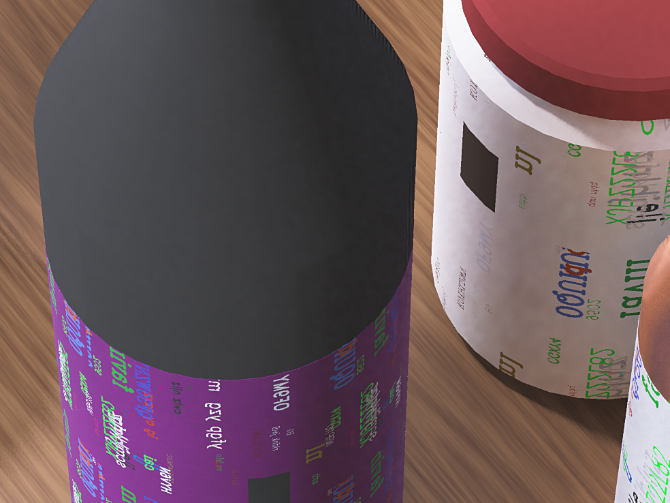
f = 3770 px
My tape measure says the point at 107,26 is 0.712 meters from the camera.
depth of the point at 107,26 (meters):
0.712
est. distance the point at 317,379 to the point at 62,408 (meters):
0.079
